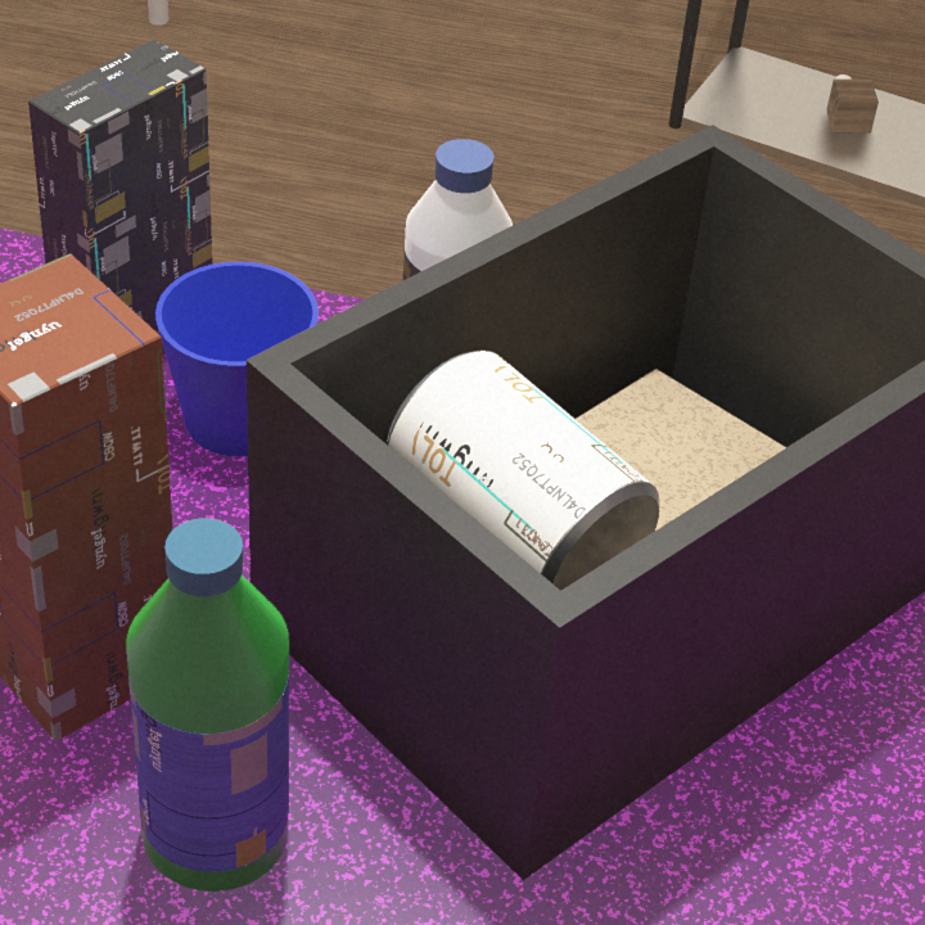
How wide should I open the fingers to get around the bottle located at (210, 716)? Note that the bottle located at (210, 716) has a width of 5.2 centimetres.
5.2 centimetres.
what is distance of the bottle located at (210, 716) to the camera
Around 64.8 centimetres.
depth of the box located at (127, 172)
Around 84.3 centimetres.
